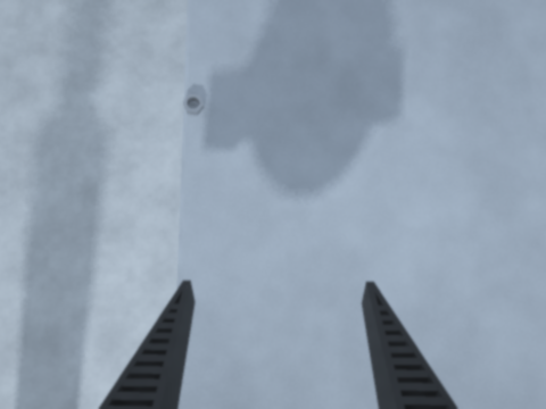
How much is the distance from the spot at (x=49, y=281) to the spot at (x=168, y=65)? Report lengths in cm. 49.2
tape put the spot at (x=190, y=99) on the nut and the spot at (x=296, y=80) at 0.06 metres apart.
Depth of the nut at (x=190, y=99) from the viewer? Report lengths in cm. 22.1
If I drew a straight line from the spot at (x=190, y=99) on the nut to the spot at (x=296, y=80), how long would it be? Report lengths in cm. 6
